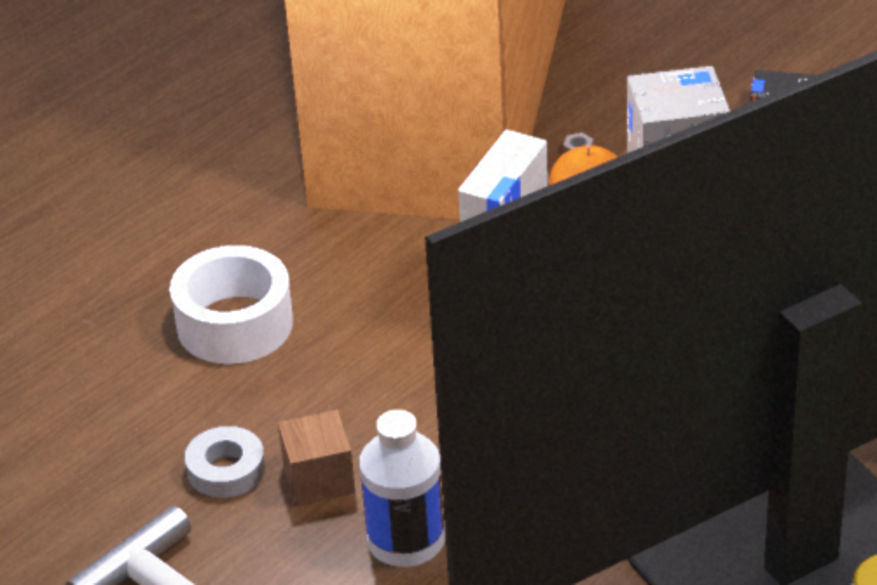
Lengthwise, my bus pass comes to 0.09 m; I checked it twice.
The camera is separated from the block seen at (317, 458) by 2.02 m.
